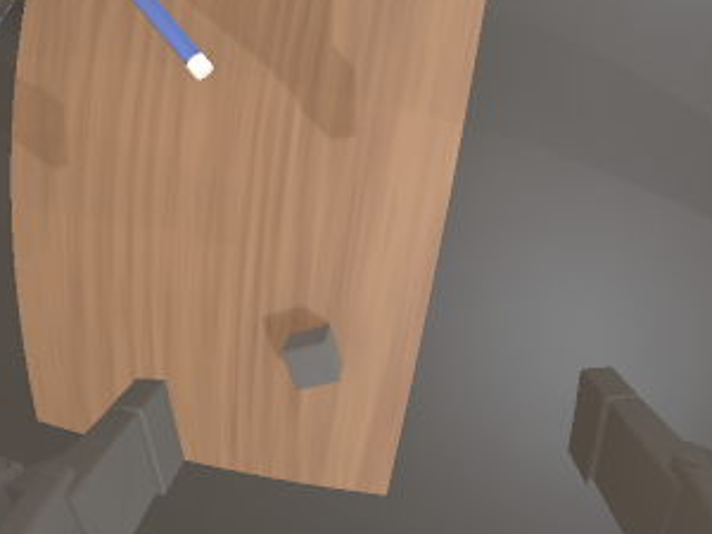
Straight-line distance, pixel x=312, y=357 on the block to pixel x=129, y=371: 116 mm.
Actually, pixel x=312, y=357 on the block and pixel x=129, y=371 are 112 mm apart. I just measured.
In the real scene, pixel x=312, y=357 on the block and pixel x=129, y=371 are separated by 112 mm, point to point.
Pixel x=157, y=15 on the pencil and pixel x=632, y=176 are 227 mm apart.
